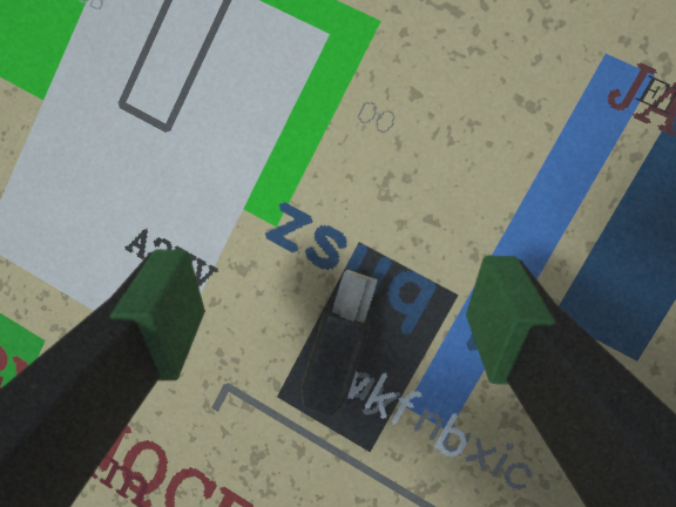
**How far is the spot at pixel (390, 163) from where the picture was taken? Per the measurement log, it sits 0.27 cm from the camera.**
Roughly 13.5 cm. The 0.27 cm figure must have the wrong number or unit.

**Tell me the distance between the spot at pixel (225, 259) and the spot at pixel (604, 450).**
Roughly 12.4 cm.

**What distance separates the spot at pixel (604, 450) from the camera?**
Roughly 6.4 cm.

